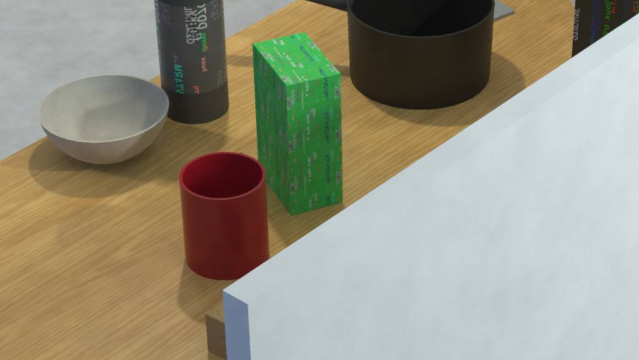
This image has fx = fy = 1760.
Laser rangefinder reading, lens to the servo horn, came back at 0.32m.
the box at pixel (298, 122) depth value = 1.78m.
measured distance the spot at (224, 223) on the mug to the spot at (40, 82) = 1.86m.
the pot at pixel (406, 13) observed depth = 2.12m.
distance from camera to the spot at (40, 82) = 3.49m.
